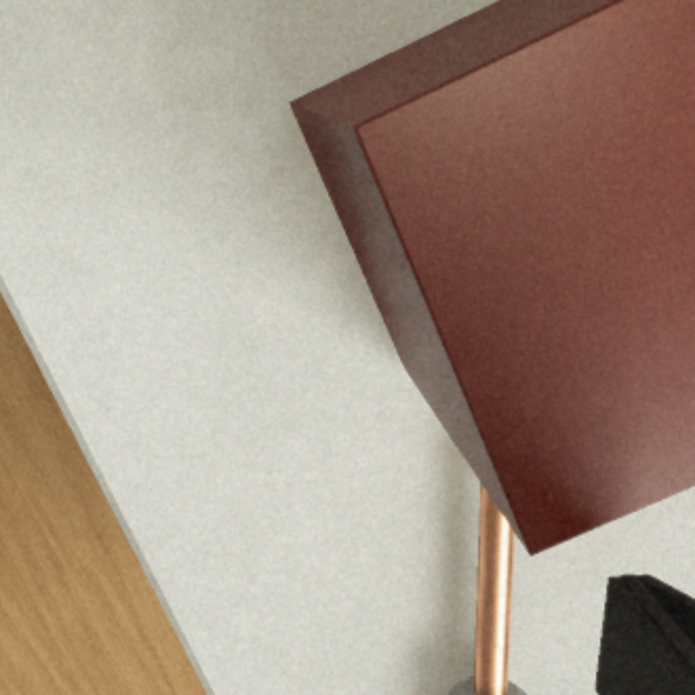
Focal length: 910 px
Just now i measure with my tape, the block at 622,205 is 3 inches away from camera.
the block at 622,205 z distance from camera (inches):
3
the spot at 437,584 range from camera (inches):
6
